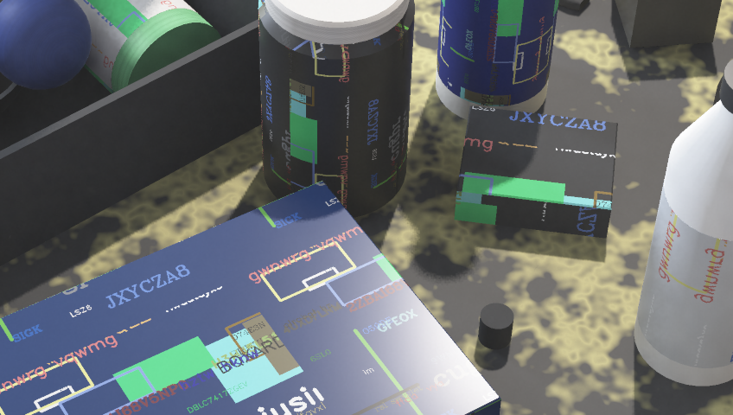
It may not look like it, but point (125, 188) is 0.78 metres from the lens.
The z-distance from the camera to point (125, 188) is 0.78 metres.
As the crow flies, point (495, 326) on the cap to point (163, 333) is 0.14 metres.
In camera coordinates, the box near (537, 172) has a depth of 0.77 metres.
